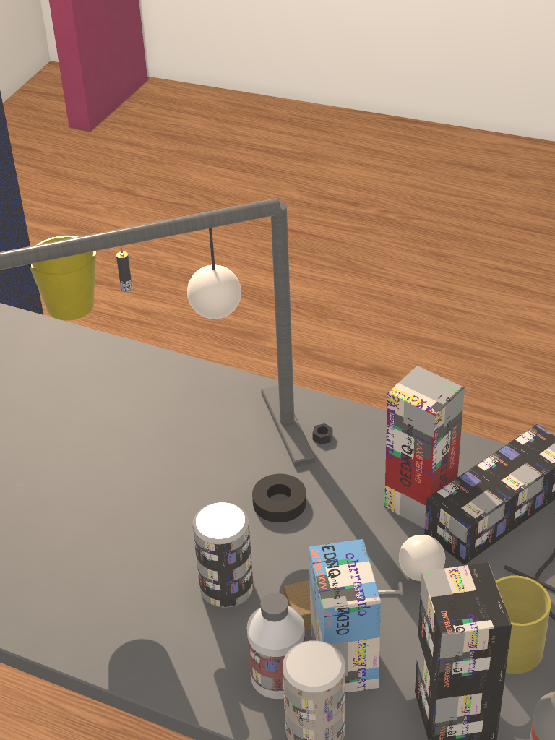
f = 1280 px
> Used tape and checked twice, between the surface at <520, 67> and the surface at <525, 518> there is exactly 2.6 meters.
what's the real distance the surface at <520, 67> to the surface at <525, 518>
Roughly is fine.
It comes to 2.6 meters.
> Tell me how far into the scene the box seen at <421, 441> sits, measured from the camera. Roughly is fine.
That's 1.5 meters.
